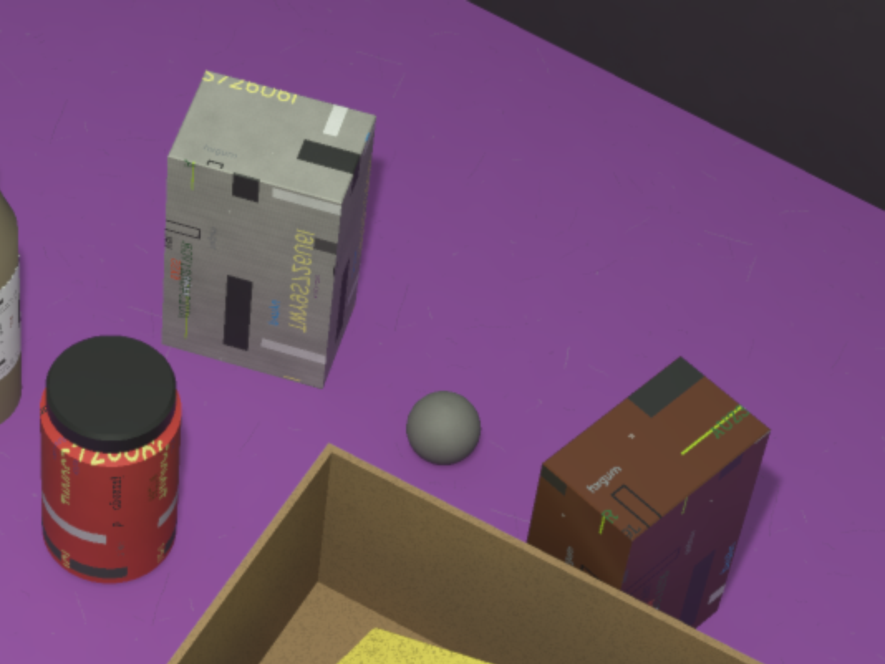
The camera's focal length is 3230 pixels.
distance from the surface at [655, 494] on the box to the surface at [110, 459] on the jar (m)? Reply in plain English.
They're about 0.27 m apart.

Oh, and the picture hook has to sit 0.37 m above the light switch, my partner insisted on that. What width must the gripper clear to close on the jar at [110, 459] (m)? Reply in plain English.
Just about 0.07 m.

